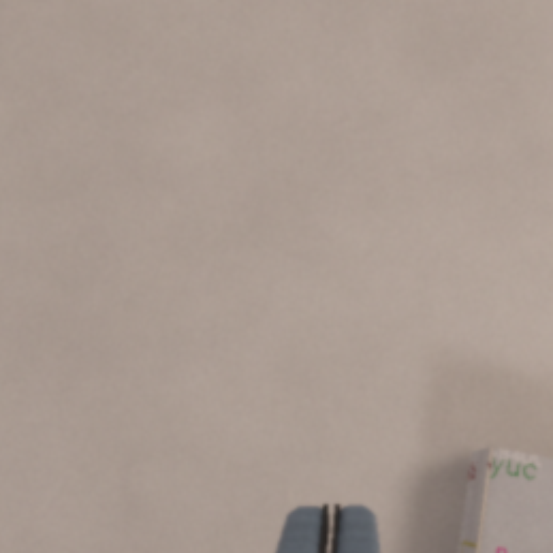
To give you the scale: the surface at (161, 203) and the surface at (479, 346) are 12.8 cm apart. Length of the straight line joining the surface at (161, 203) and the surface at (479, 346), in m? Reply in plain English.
It comes to 0.128 meters.
